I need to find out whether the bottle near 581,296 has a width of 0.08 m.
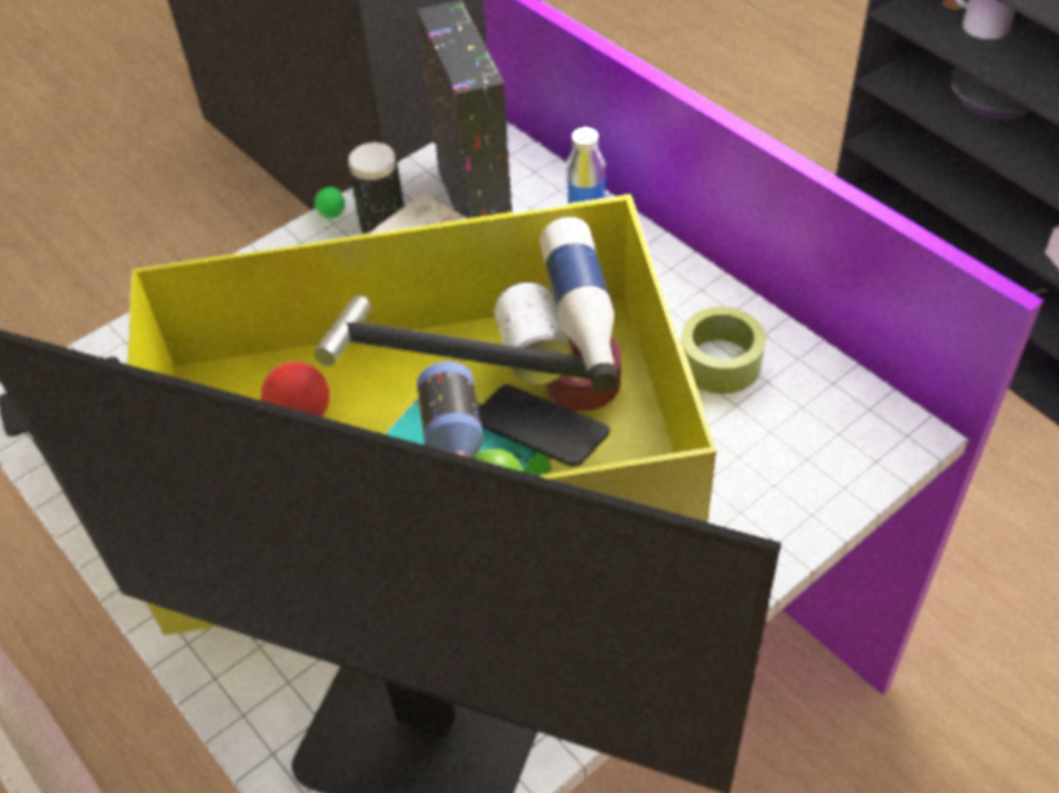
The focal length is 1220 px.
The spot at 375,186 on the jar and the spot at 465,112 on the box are 0.19 m apart.
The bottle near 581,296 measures 0.06 m across.
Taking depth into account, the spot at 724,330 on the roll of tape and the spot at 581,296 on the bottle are 0.26 m apart.
